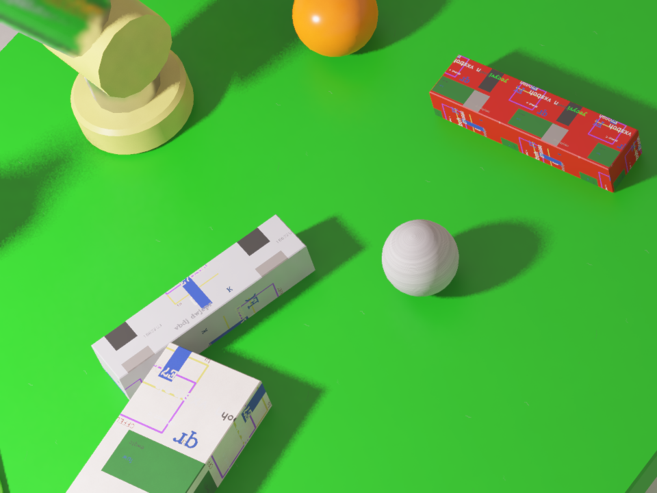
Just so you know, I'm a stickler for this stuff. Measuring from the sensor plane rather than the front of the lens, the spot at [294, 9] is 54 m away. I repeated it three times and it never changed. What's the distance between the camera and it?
It looks closer to 2.15 m, so I'd double-check that 54 m.

